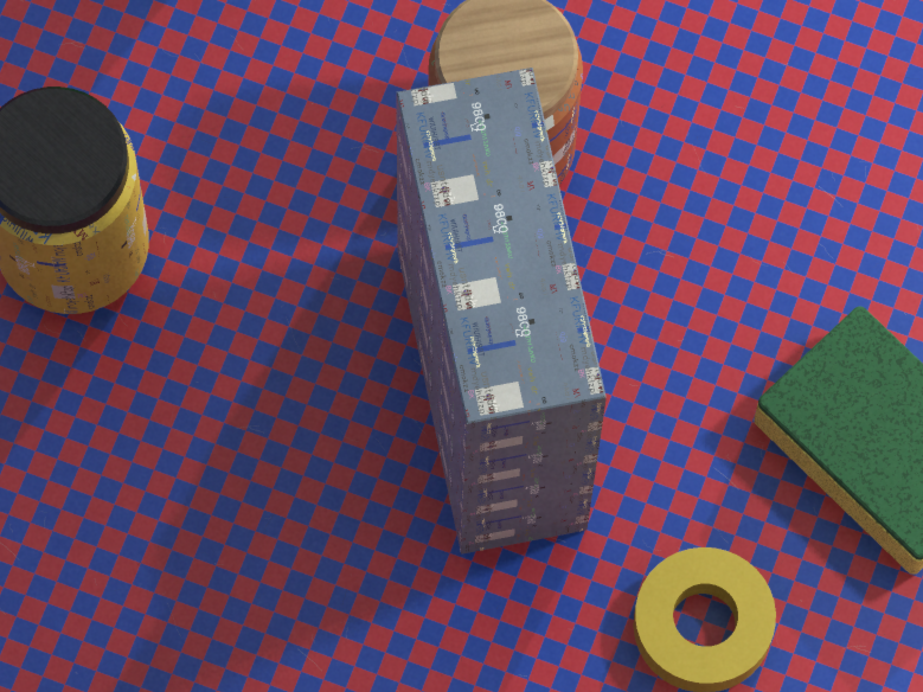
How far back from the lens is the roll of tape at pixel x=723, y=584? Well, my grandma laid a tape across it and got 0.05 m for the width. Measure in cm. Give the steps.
Physical span: about 5.0 cm (given)
Endpoints: (637, 606), (772, 633)
Span in pixels = sqrt((772 - 637)^2 + (633 - 606)^2) = 138 px
Focal length: about 4150 px
Distance = focal length * physical span / span in pixels = 4150 * 5.0 / 138 = 150.4 cm
